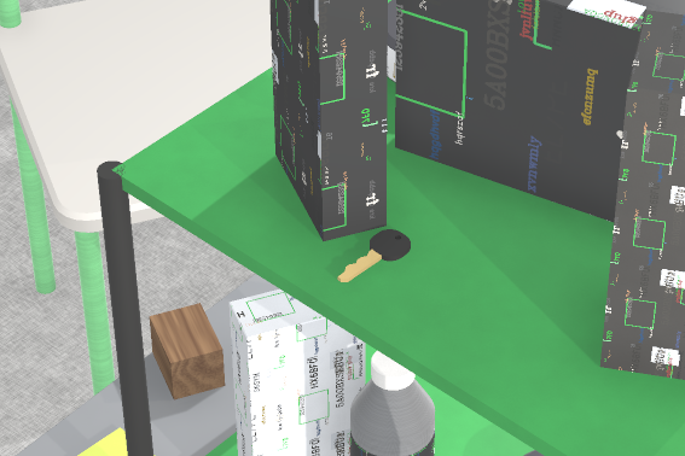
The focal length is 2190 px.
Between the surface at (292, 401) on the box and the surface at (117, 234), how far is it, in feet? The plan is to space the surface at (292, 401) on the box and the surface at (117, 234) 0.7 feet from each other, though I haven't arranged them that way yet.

0.6

